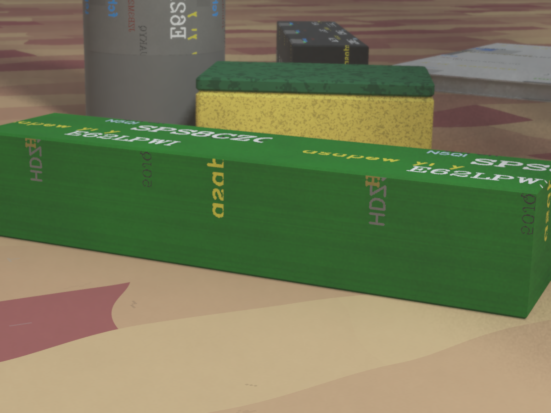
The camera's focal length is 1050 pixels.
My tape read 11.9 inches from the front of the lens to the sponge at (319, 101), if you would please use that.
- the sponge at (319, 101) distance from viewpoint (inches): 11.9
